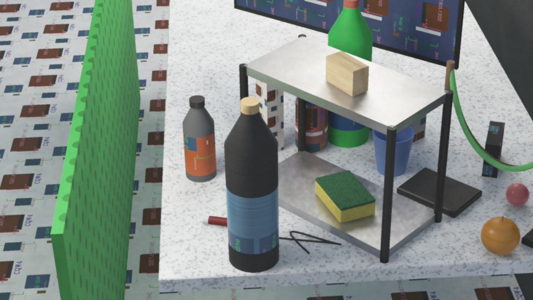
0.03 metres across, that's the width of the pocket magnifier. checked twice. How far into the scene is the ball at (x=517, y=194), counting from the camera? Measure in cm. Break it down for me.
Real size ≈ 4.1 cm
Edges: (509, 186), (525, 202)
Size in the image = sqrt((525 - 509)^2 + (202 - 186)^2) = 23 px
Focal length ≈ 1030 px
Distance from the camera = focal length * real size / size in the image = 1030 * 4.1 / 23 = 183.6 cm
